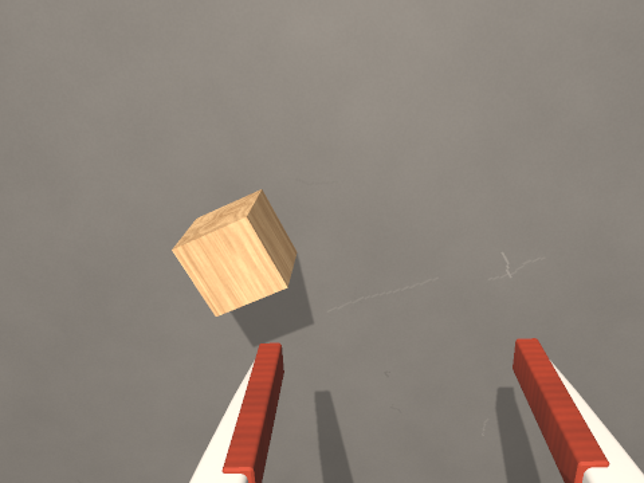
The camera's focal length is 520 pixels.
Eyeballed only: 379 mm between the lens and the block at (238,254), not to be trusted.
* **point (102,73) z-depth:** 159 mm
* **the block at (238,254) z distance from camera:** 153 mm
